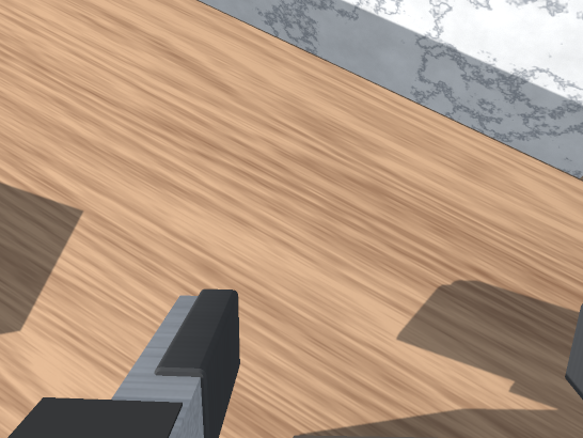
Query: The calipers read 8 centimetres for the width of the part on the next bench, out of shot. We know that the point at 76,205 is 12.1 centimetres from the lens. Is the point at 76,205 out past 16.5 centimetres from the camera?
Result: No
